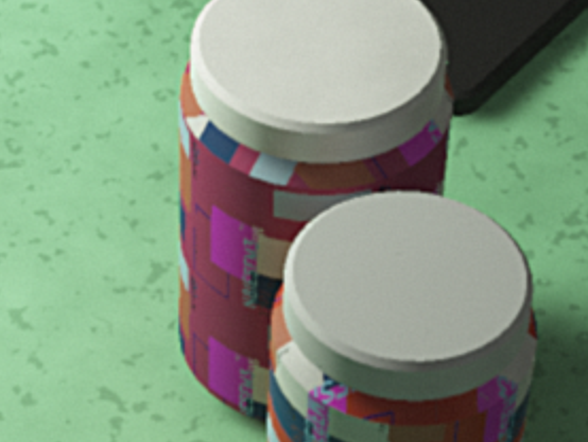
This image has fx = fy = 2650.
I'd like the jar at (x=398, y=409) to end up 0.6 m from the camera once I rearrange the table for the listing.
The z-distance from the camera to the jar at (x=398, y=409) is 0.69 m.
